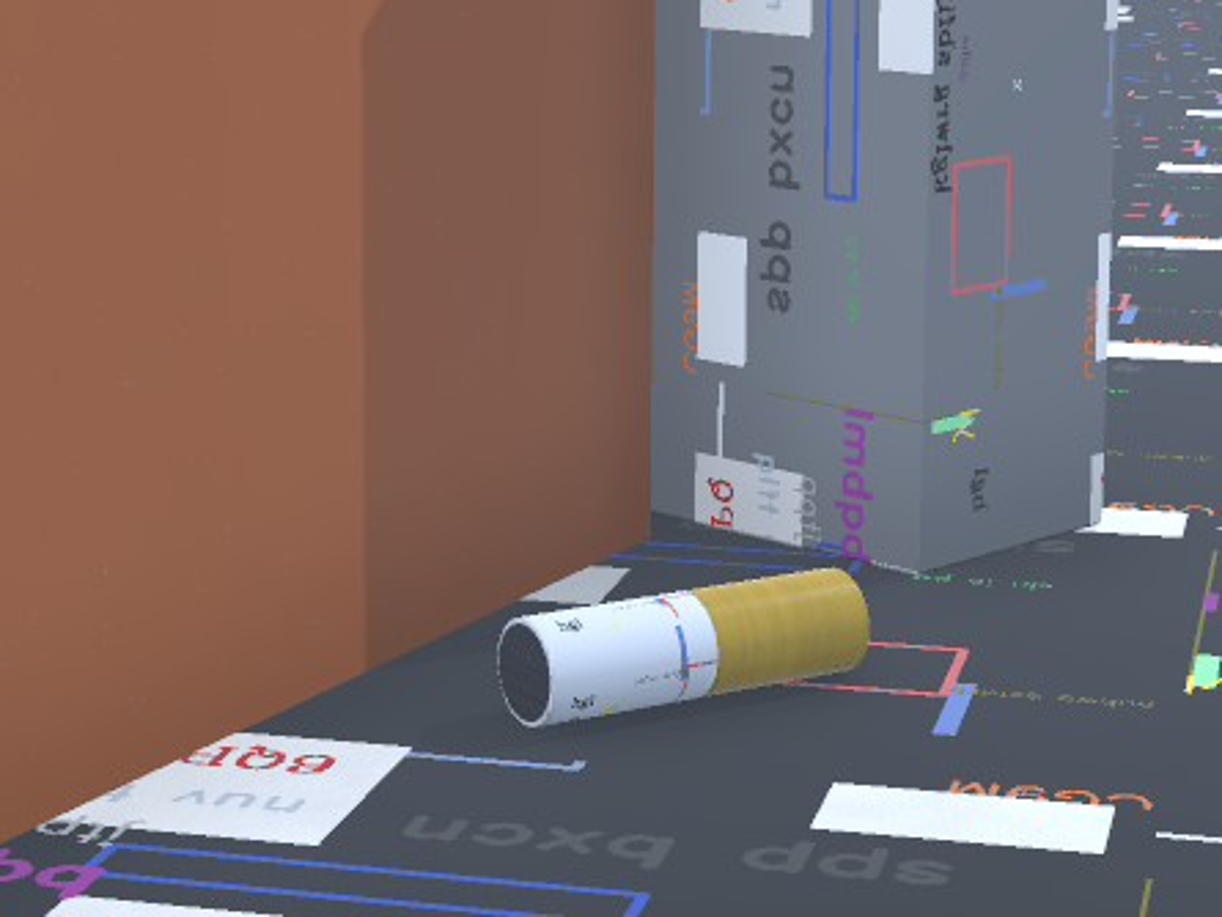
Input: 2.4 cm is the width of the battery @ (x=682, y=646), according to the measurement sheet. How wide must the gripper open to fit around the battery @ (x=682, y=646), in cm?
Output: Using the given value, 2.4 cm.
